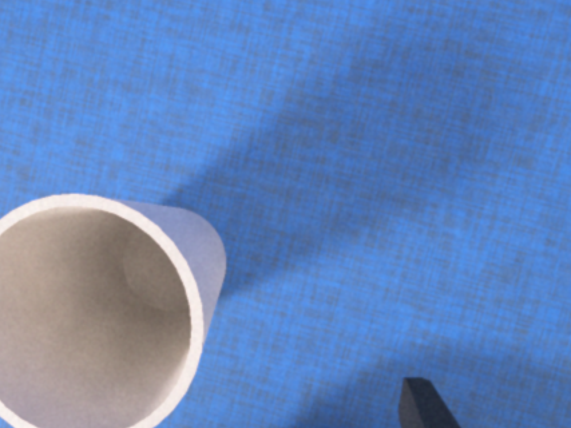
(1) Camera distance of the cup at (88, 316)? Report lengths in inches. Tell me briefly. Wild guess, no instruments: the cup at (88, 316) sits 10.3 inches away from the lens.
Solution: The depth of the cup at (88, 316) is 8.7 inches.
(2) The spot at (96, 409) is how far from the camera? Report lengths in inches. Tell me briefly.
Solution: In camera coordinates, the spot at (96, 409) has a depth of 6.9 inches.
